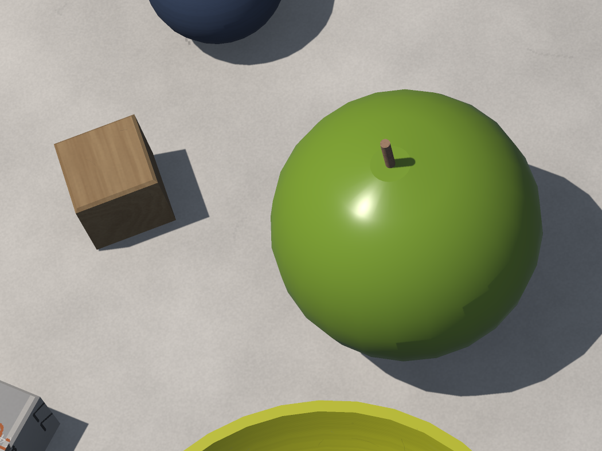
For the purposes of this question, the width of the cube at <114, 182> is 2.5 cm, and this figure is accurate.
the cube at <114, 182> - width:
2.5 cm
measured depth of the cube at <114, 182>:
53.1 cm
